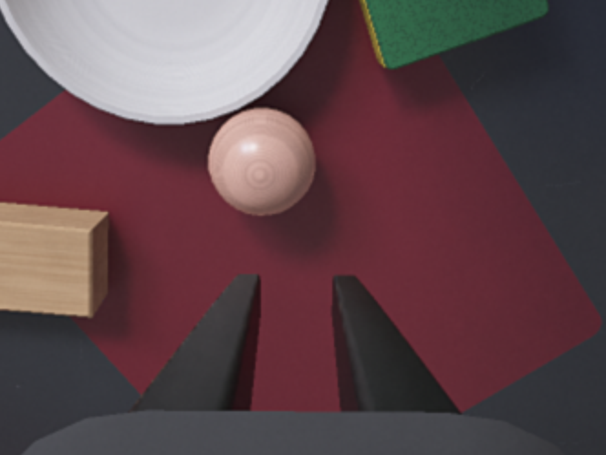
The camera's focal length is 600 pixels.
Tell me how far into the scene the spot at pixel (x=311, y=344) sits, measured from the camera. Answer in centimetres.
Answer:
about 32 cm
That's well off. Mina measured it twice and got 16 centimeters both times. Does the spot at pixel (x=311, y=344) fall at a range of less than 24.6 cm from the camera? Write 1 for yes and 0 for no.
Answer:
1
